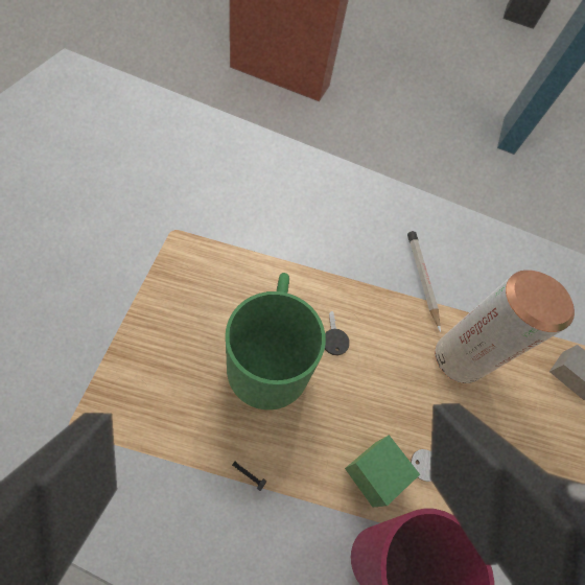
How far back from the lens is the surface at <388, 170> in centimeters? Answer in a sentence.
The range from the camera to the surface at <388, 170> is 183 cm.
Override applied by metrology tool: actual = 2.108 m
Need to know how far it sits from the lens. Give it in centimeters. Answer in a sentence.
Along the camera's viewing axis, the surface at <388, 170> is 210.8 cm out.
